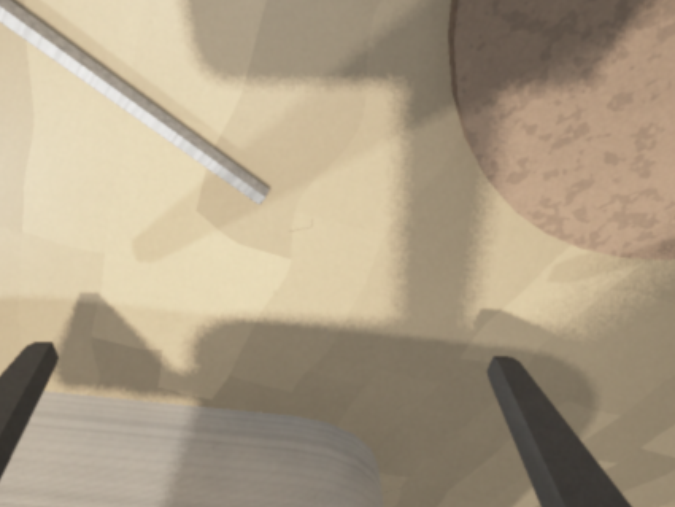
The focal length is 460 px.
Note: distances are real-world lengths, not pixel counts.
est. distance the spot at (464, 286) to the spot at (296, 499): 7 cm
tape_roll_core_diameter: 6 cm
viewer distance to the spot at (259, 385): 13 cm
